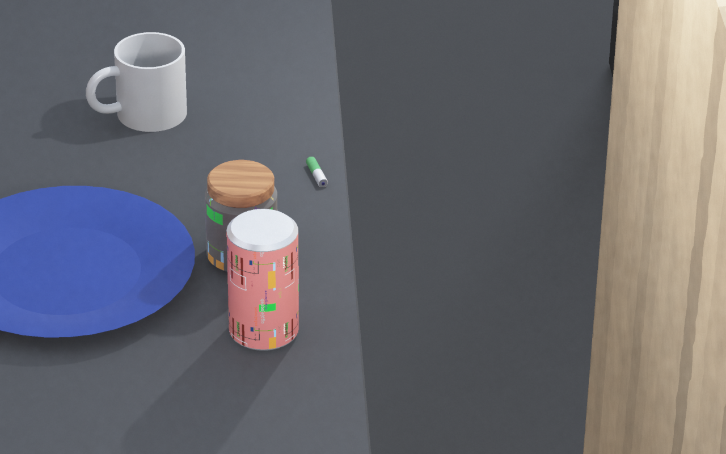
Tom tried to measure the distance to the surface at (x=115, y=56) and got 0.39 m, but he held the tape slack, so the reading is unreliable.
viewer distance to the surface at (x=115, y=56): 2.67 m.
